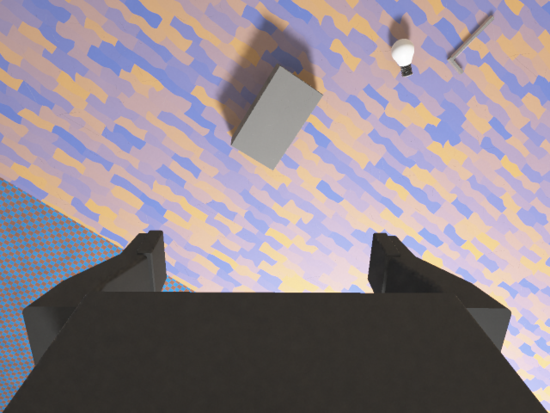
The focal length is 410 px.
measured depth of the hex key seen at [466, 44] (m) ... 0.438
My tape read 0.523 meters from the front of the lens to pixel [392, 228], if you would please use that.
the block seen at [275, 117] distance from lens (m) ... 0.421
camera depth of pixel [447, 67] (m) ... 0.451
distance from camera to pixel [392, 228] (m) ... 0.523
